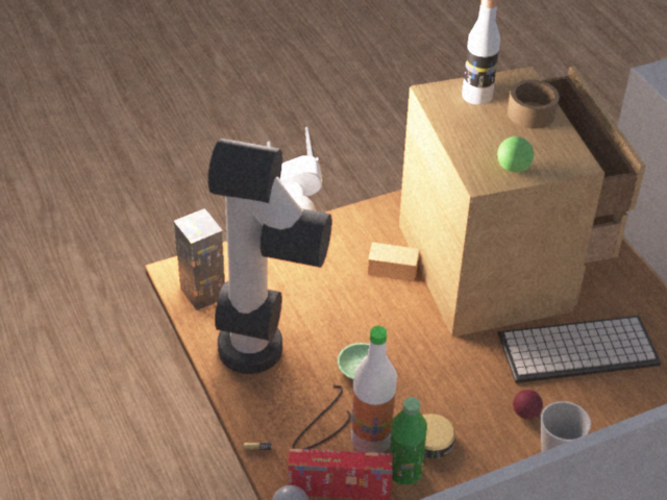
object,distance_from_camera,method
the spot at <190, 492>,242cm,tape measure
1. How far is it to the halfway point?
121cm
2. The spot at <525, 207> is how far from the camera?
Around 169cm
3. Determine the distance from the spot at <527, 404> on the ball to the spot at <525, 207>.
Around 27cm
